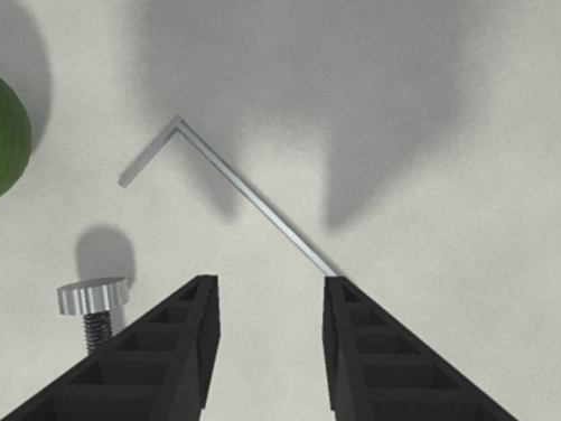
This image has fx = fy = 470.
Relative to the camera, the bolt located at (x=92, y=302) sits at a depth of 12.8 cm.
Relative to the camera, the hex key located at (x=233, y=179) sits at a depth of 13.7 cm.
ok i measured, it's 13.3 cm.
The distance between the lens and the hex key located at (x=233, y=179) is 13.3 cm.
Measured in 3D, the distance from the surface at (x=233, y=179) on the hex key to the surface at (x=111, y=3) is 6.3 cm.
